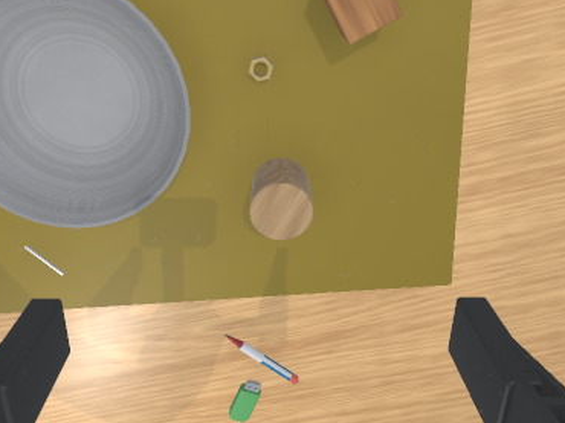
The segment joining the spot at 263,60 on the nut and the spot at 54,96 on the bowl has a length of 16 cm.
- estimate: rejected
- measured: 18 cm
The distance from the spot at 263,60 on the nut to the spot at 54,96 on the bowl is 18 cm.
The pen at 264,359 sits 55 cm from the camera.
